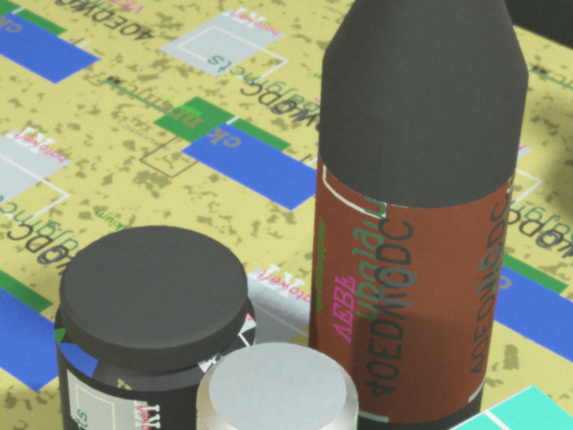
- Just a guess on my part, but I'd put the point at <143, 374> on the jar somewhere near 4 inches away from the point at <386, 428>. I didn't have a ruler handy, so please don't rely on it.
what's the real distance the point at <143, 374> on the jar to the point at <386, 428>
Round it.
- 5 inches
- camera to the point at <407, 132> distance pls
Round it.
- 21 inches
